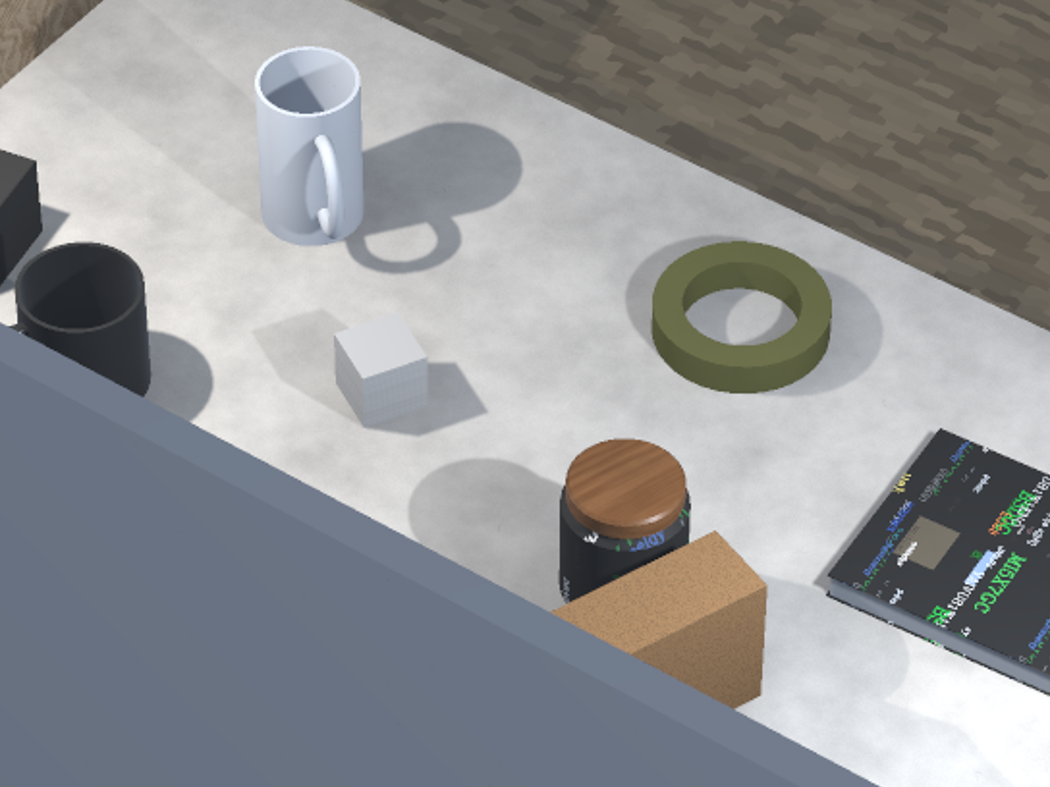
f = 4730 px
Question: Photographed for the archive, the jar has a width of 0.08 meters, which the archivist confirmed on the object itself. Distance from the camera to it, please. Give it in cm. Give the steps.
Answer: Actual size ≈ 8.0 cm (given)
Opposite edges: (560, 520), (688, 520)
Size in the image = 688 - 560 = 128 px
Depth = focal length * actual size / size in the image = 4730 * 8.0 / 128 = 295.6 cm
